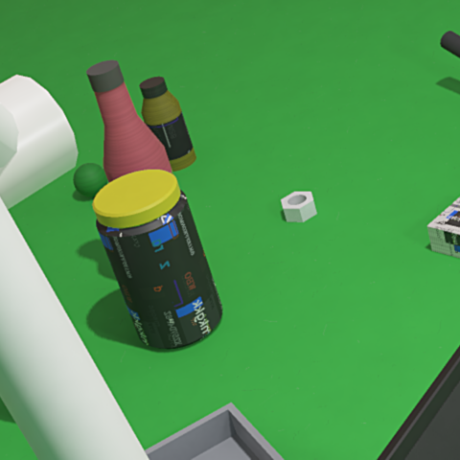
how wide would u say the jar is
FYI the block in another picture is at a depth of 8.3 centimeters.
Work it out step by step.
Distance from the camera ≈ 100.3 cm
Edges: (114, 274), (201, 245)
Size in pixels = √((201 − 114)² + (274 − 245)²) = 92 px
Focal length ≈ 1140 px
Actual size = distance from the camera × size in pixels ÷ focal length = 100.3 × 92 ÷ 1140 = 8.1 cm
